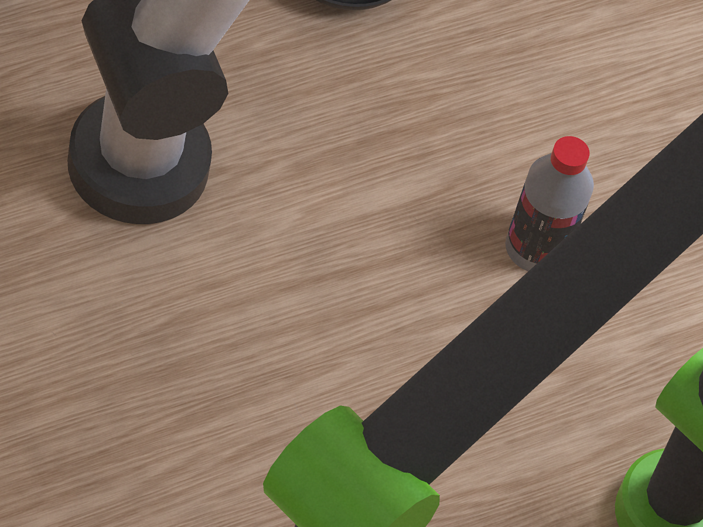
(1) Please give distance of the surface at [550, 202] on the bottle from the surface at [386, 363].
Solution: About 19 cm
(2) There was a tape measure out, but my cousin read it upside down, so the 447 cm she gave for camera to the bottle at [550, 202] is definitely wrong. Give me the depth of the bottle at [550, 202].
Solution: About 247 cm
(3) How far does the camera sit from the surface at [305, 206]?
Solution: About 256 cm
